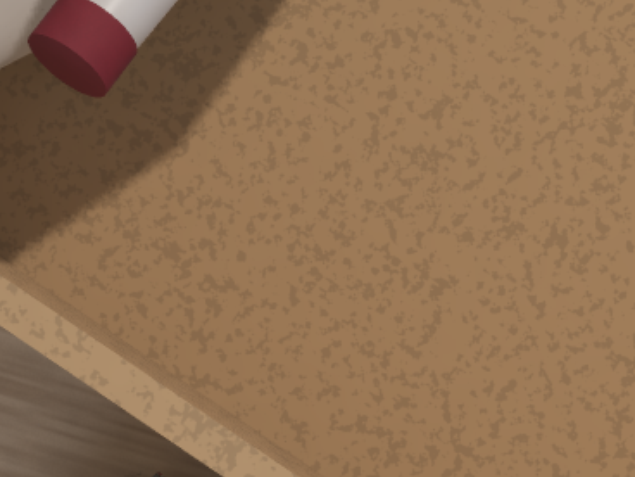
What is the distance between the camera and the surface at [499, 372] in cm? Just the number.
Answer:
100.5
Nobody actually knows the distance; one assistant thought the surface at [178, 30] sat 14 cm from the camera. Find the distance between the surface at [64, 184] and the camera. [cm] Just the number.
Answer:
100.7
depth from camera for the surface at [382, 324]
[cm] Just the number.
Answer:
100.6
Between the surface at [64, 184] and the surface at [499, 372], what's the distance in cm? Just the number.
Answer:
18
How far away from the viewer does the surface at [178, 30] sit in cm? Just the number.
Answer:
101.1
